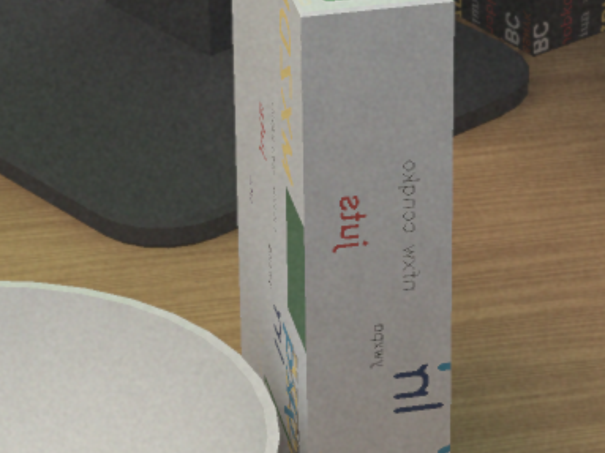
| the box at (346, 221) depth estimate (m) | 0.844 |
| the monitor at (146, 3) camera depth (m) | 1.173 |
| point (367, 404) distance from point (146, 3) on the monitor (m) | 0.332 |
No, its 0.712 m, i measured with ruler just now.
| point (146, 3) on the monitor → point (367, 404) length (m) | 0.712 |
